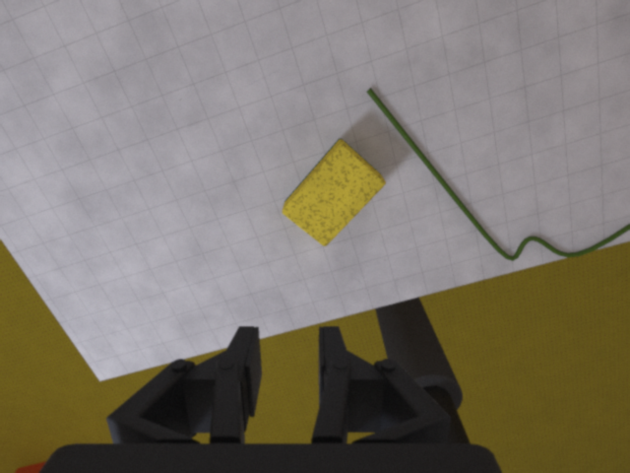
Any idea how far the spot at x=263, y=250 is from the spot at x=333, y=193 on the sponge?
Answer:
12.3 centimetres
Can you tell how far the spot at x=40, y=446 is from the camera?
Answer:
157.6 centimetres
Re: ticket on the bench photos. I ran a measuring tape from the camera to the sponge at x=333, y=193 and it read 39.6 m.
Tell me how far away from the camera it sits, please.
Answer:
It looks closer to 39.6 centimetres, so I'd double-check that 39.6 m.
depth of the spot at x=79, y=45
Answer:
37.8 centimetres
